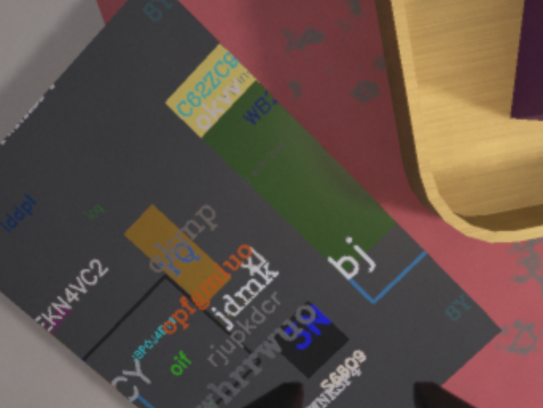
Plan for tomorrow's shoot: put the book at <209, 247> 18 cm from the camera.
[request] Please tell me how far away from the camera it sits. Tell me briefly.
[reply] The depth of the book at <209, 247> is 24.5 cm.
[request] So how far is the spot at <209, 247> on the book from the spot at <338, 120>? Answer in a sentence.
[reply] The distance from the spot at <209, 247> on the book to the spot at <338, 120> is 8.2 cm.
